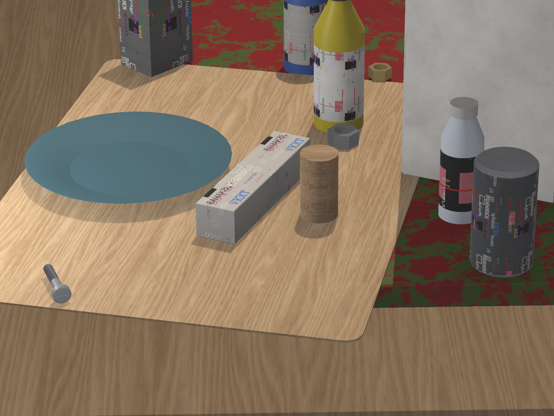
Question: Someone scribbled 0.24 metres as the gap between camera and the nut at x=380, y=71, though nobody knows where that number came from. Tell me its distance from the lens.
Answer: About 2.43 metres.

